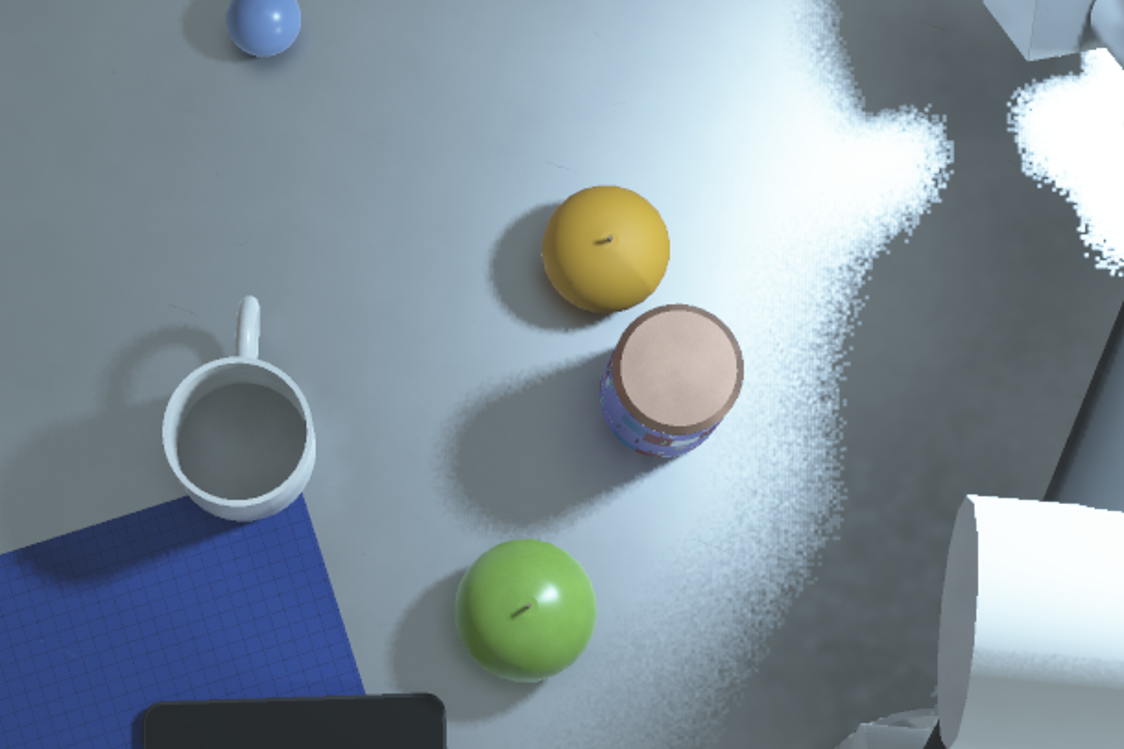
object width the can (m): 0.07
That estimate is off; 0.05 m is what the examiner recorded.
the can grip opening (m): 0.05
